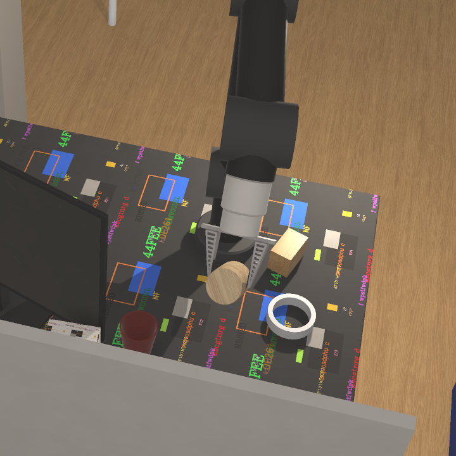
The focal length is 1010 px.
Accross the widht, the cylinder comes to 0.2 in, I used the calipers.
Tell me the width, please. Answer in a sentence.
I think there's been a mix-up: it looks like 0.2 feet, not 0.2 in.

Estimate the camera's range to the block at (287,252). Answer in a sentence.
Its depth is about 6.7 feet.

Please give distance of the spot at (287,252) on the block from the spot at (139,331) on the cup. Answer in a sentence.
My estimate is 1.2 feet.

